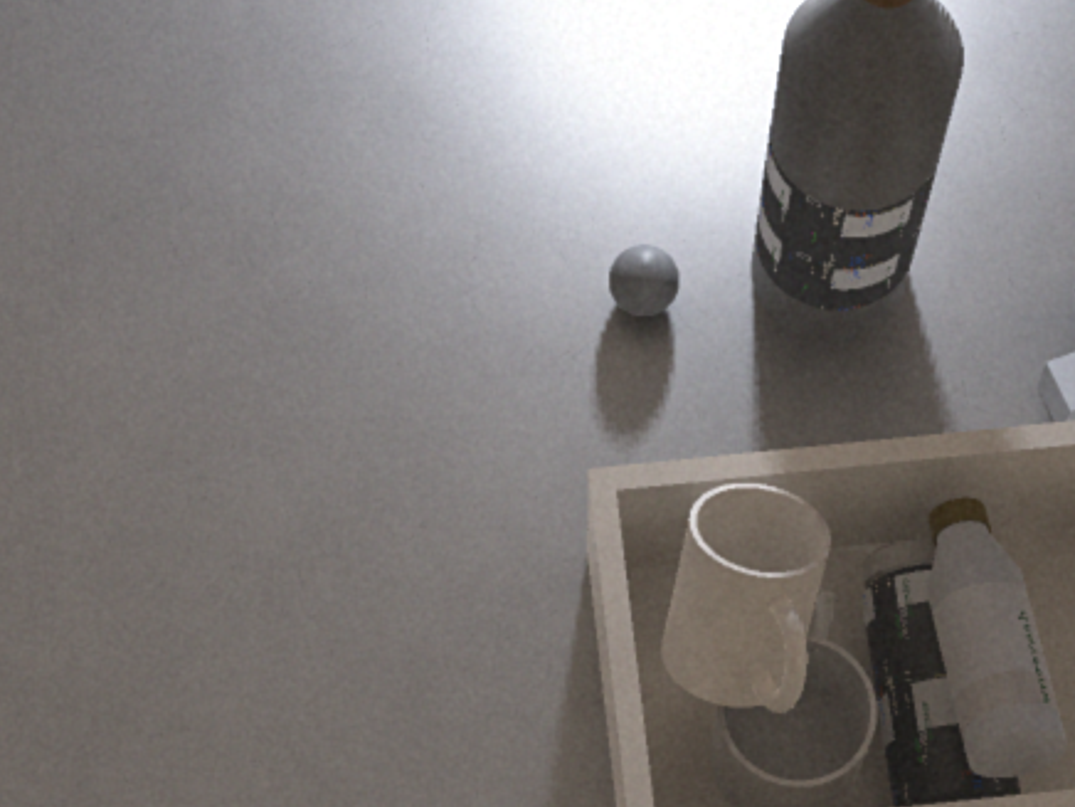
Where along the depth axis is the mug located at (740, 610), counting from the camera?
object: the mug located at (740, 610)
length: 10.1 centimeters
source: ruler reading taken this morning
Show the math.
Actual size = 10.1 cm (as stated)
Opposite edges: (725, 705), (766, 487)
Size in pixels = √((766 - 725)² + (705 - 487)²) = 222 px
Focal length ≈ 2520 px
Distance from the camera = focal length · actual size / size in pixels = 2520 · 10.1 / 222 = 114.6 cm
